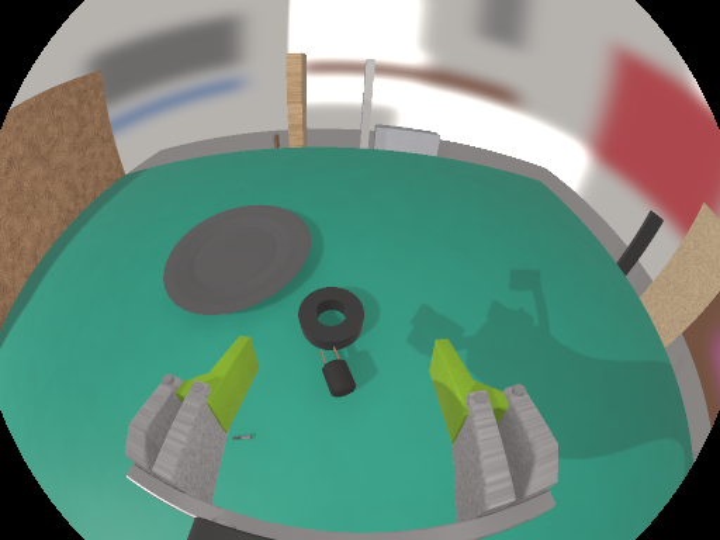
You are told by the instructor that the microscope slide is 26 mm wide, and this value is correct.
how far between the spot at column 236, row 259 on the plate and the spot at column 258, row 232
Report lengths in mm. 62
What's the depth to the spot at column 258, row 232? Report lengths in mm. 344
